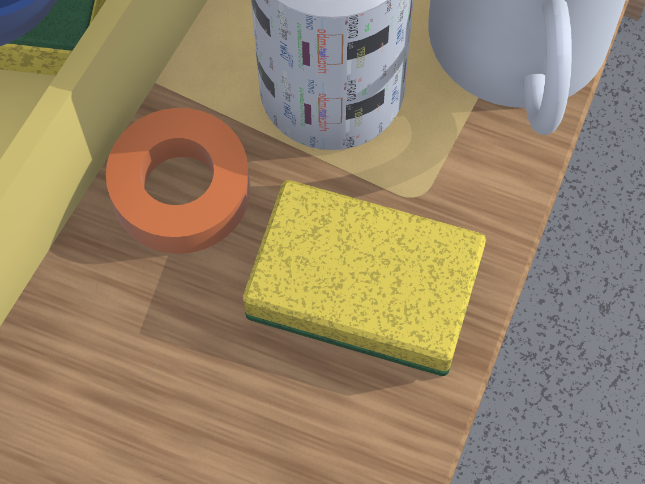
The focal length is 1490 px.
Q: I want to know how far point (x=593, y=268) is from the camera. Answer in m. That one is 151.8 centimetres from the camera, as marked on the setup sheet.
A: 1.518 m
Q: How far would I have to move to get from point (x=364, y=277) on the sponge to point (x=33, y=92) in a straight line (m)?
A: about 0.178 m
